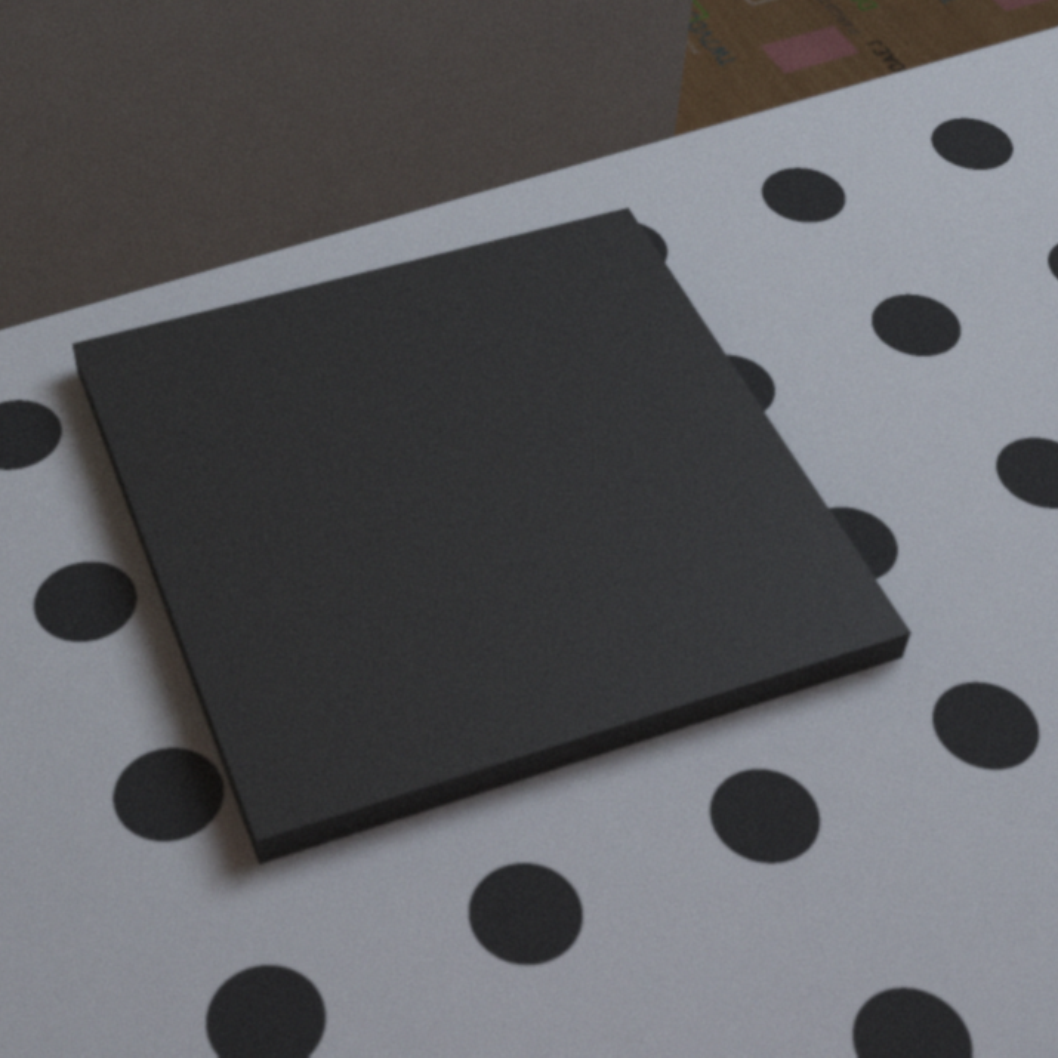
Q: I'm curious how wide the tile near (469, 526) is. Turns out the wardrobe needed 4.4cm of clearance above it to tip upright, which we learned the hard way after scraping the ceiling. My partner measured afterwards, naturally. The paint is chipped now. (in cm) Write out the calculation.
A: Distance ≈ 26.7 cm
Edge pixels: (163, 605), (763, 412)
Span in the image = √((763 - 163)² + (605 - 412)²) = 630 px
Focal length ≈ 1960 px
Actual span = distance × span in the image / focal length = 26.7 × 630 / 1960 = 8.6 cm
